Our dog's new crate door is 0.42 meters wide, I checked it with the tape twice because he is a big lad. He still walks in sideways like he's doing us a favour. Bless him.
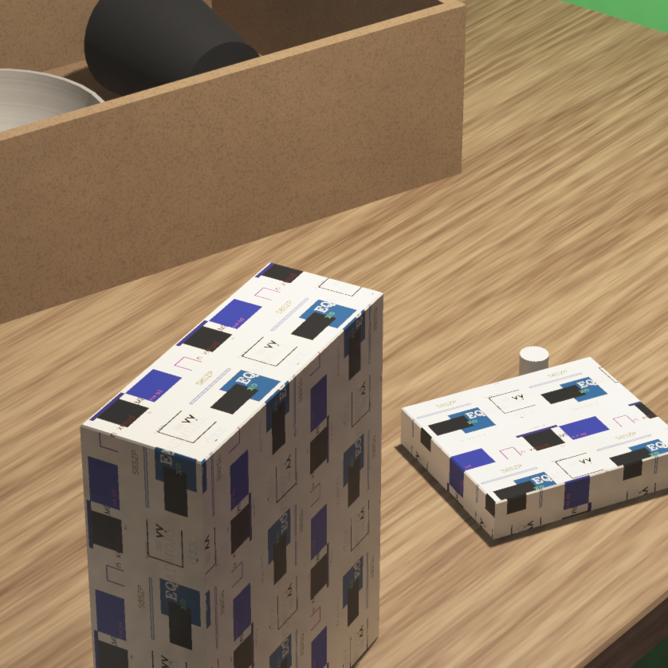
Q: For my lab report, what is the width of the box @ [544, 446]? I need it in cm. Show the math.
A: Depth: about 141.9 cm
Opposite edges: (434, 477), (657, 416)
Size in pixels = sqrt((657 - 434)^2 + (477 - 416)^2) = 231 px
Focal length: about 2630 px
True size = depth * size in pixels / focal length = 141.9 * 231 / 2630 = 12.5 cm
